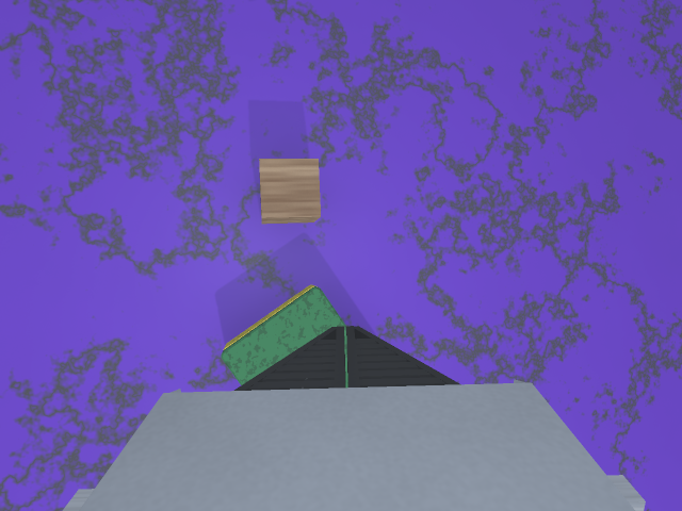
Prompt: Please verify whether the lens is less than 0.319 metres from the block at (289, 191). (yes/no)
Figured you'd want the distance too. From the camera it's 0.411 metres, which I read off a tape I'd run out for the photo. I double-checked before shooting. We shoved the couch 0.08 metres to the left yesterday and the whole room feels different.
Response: no

